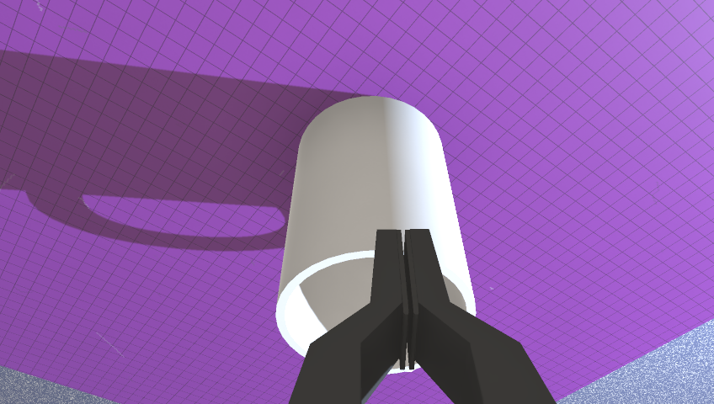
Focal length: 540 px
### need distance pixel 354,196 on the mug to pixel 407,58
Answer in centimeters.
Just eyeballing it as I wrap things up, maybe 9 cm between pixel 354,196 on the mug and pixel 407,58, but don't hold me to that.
They're about 7 cm apart.

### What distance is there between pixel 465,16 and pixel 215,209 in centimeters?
Close to 15 cm.

